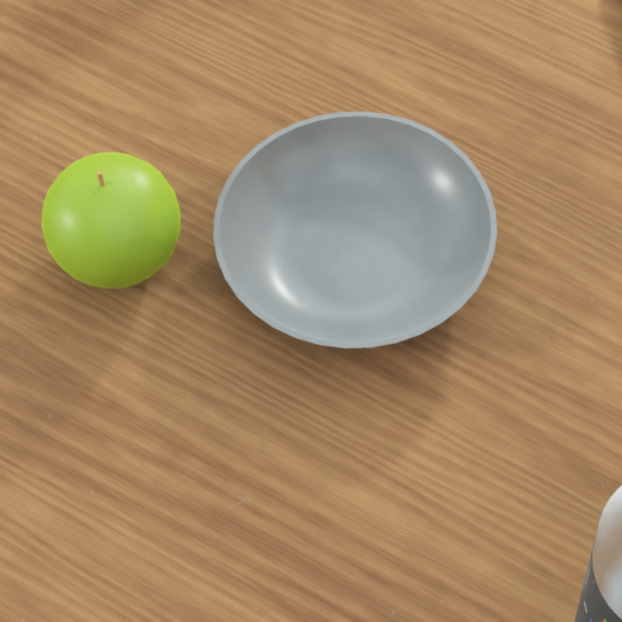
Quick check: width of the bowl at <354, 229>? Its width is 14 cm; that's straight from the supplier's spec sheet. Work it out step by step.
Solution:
True size ≈ 14.0 cm (from the question)
There's nothing to calculate: the width is 14.0 cm.
